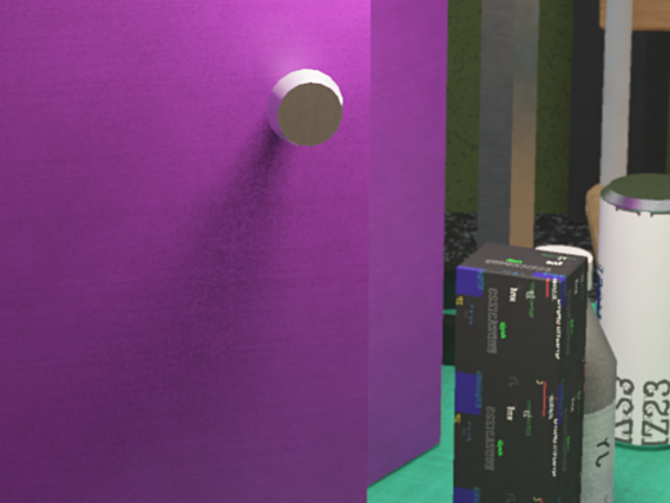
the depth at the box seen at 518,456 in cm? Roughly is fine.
117
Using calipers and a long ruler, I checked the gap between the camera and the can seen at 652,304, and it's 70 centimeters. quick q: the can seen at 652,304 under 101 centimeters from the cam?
Yes.
